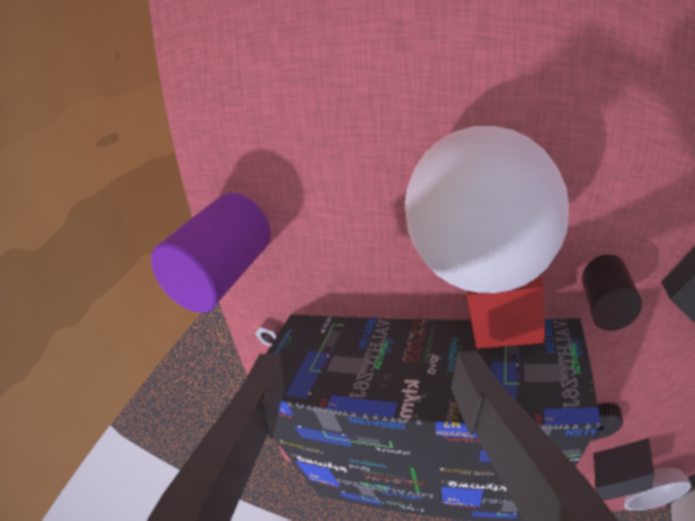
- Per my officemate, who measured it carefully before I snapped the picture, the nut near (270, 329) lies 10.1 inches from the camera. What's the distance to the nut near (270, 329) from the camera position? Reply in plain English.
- The distance from the camera to the nut near (270, 329) is 10.1 inches.
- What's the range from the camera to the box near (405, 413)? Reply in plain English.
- Seen from the camera, the box near (405, 413) lies at a depth of 6.3 inches.
